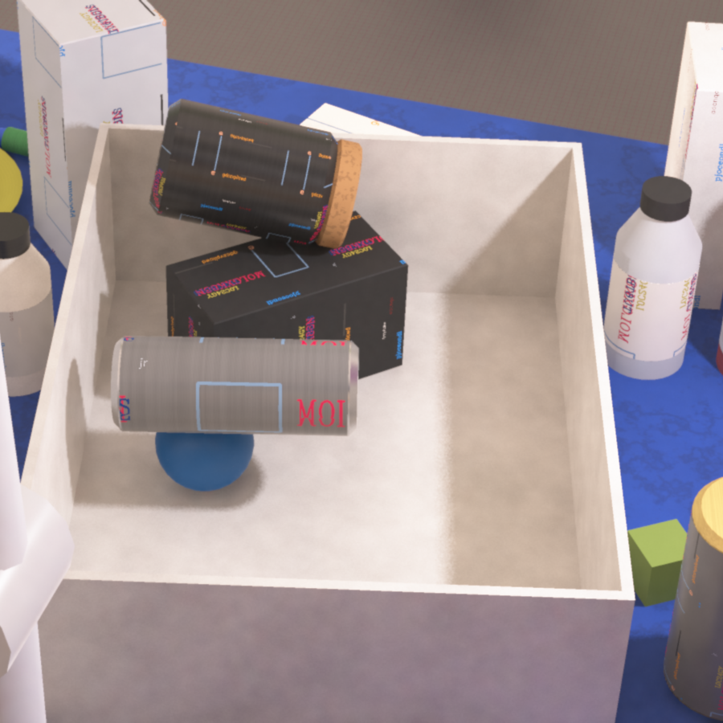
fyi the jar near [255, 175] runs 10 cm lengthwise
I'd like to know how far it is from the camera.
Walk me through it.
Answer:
True size = 10.0 cm (from the question)
Edges: (158, 154), (355, 197)
Apparent size = √((355 − 158)² + (197 − 154)²) = 202 px
Focal length ≈ 2070 px
Depth = focal length × true size ÷ apparent size = 2070 × 10.0 ÷ 202 = 102.5 cm
